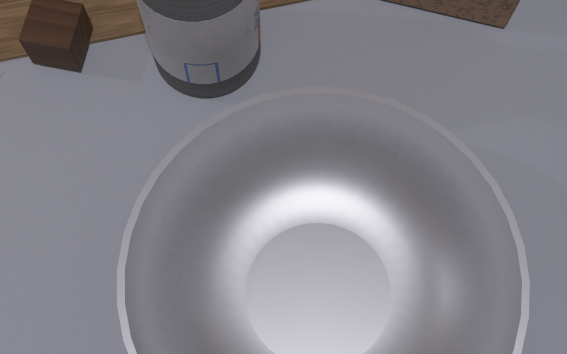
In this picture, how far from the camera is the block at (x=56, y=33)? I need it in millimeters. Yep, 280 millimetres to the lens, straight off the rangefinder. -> 280 mm.
